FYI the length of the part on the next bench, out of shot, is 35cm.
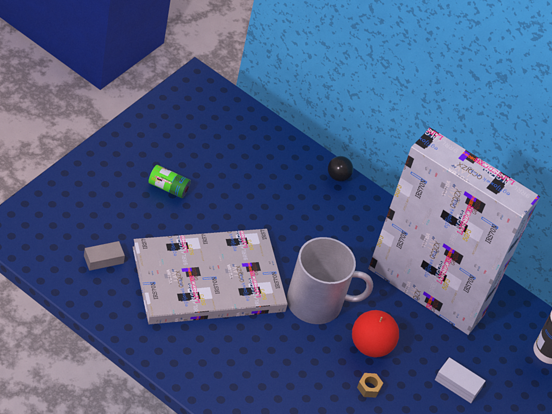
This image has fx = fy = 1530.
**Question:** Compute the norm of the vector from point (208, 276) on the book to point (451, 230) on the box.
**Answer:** 38cm

